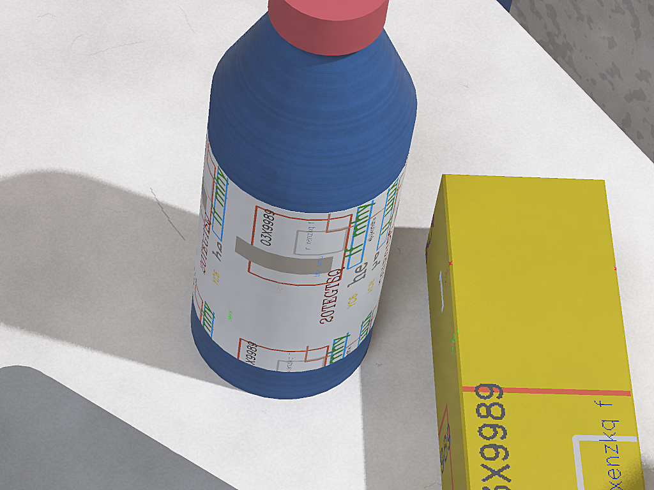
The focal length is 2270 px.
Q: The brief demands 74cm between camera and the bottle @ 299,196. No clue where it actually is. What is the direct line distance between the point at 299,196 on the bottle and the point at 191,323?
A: 10.2cm
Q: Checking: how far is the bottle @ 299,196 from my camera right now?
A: 59cm
